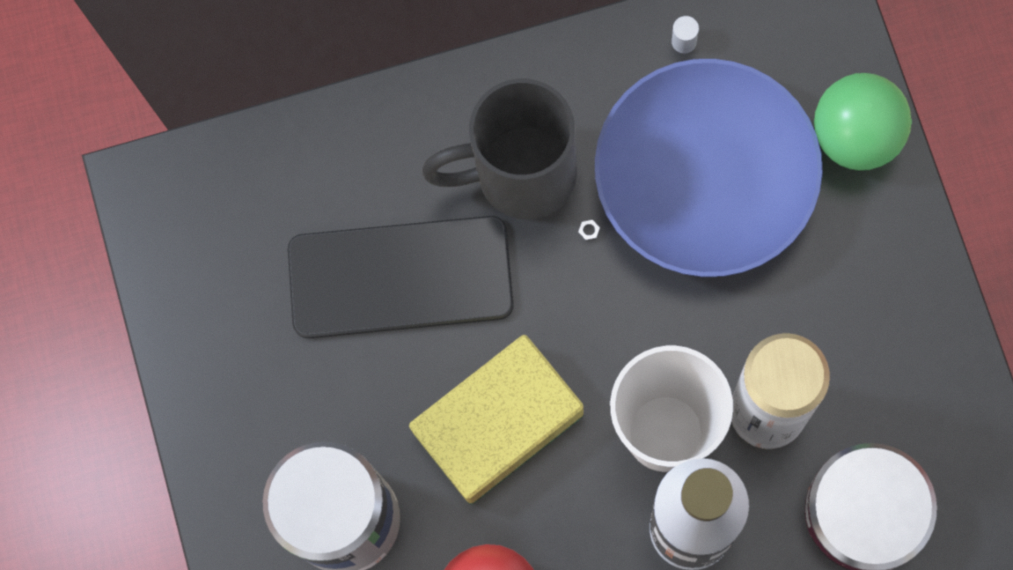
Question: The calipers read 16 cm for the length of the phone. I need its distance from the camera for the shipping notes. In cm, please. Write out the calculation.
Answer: Physical span ≈ 16.0 cm (as stated)
Opposite edges: (289, 287), (509, 266)
Span in the image = √((509 - 289)² + (287 - 266)²) = 221 px
Focal length ≈ 1780 px
Depth = focal length × physical span / span in the image = 1780 × 16.0 / 221 = 128.9 cm
